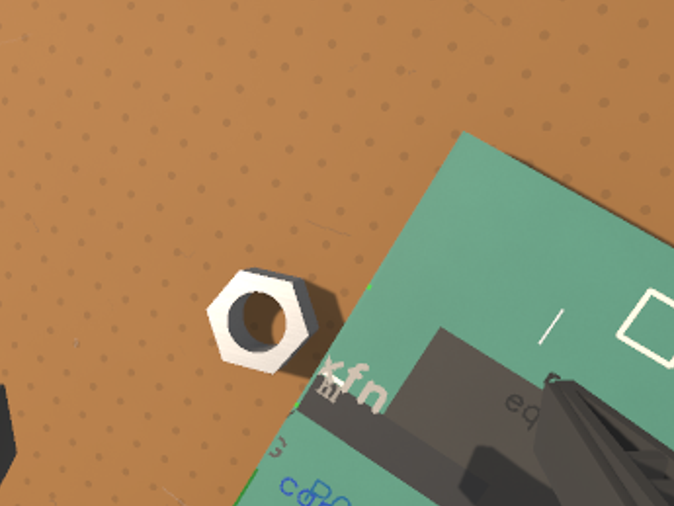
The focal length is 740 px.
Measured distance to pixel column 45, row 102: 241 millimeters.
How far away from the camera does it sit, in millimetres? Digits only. 241
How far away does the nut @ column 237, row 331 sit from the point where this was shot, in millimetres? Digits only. 223
